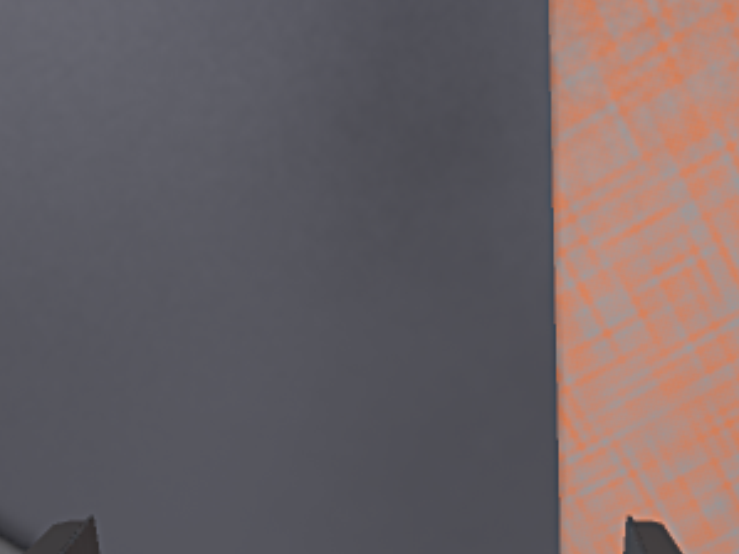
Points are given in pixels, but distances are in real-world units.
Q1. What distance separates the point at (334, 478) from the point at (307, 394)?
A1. About 24 millimetres.

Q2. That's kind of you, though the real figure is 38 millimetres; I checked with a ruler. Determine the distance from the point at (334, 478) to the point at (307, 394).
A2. 38 millimetres.

